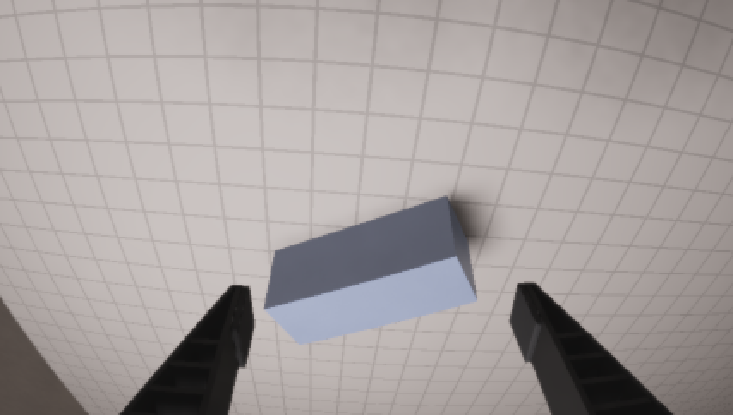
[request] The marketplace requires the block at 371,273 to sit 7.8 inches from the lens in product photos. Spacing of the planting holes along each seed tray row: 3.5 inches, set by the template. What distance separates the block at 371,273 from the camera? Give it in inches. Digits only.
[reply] 9
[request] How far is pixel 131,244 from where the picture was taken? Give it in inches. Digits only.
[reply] 10.7
